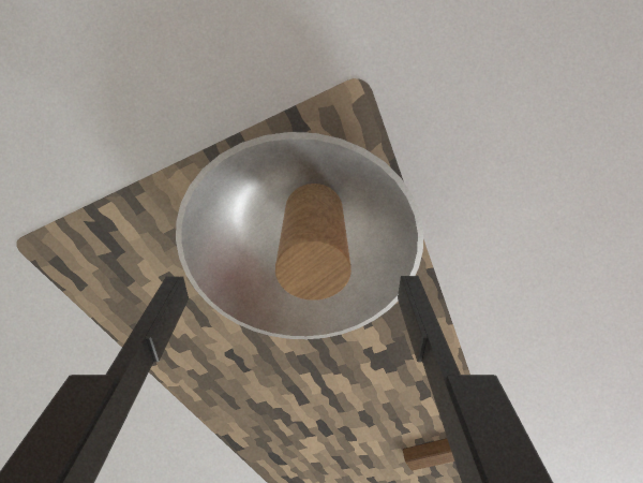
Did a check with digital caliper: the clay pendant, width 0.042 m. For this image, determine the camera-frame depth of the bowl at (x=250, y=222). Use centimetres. 22 cm
